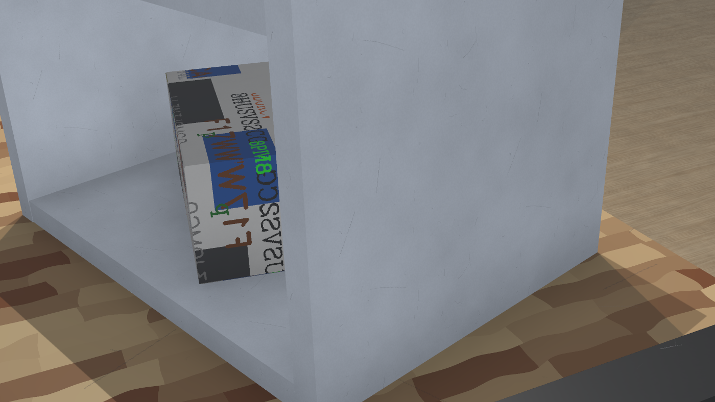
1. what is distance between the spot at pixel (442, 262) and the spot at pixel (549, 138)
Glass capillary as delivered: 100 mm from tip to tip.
A straight line from the spot at pixel (442, 262) to the spot at pixel (549, 138) would be 83 mm long.
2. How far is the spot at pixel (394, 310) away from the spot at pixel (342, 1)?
Between the spot at pixel (394, 310) and the spot at pixel (342, 1), the distance is 136 mm.
